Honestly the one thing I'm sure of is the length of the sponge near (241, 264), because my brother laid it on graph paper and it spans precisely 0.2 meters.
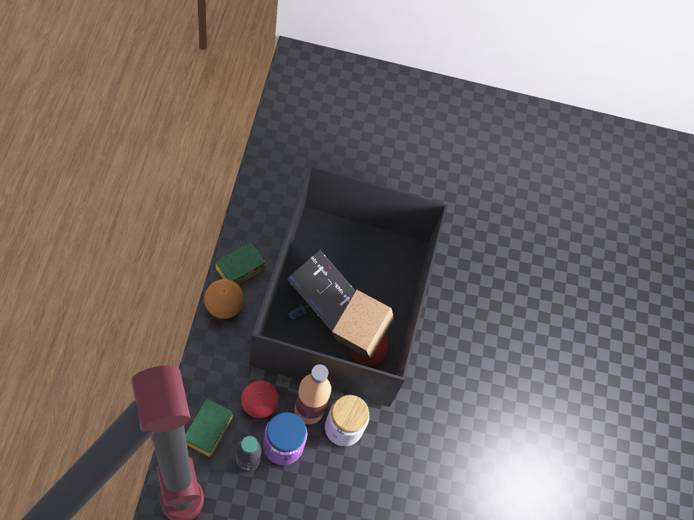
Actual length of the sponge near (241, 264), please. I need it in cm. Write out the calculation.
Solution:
Physical span ~ 20.0 cm, as given
There's nothing to calculate: the length is 20.0 cm.
